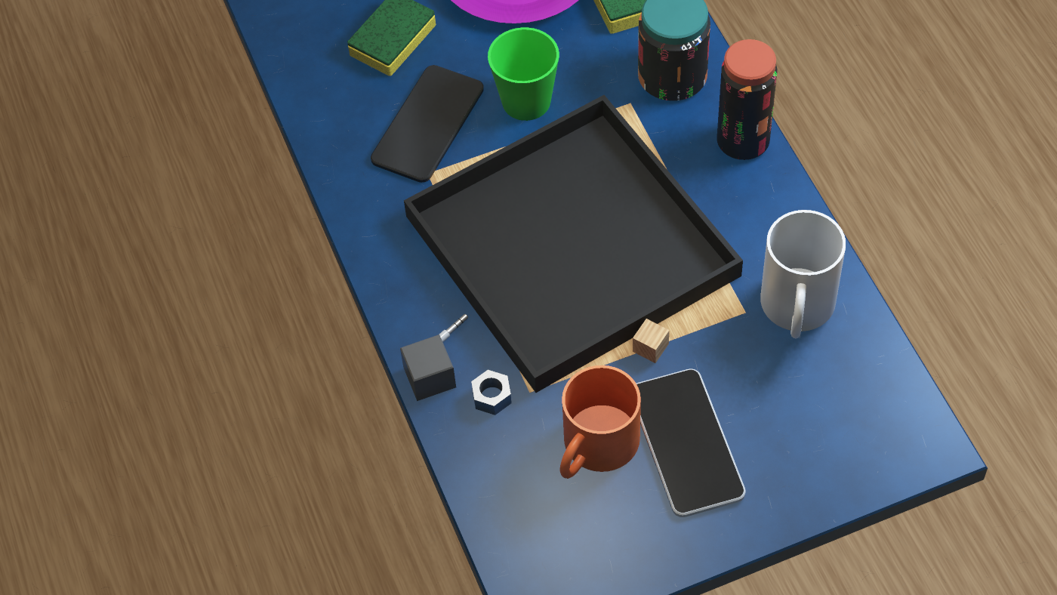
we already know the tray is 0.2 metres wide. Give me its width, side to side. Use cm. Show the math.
Actual span ≈ 20.0 cm (as stated)
Answer: 20.0 cm
